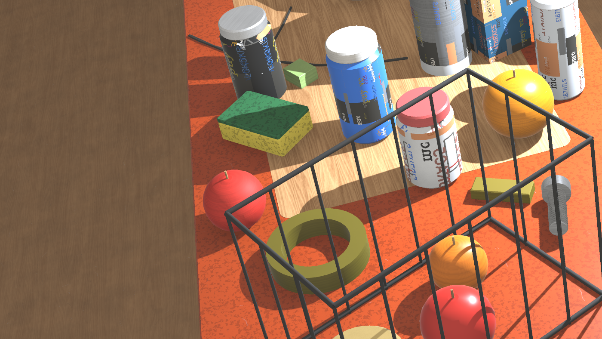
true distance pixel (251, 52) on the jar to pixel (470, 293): 50.7 cm
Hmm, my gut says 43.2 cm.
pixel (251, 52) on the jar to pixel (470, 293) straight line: 50.7 cm
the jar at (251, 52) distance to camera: 156.6 cm
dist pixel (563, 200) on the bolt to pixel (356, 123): 27.9 cm
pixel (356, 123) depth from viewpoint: 149.2 cm
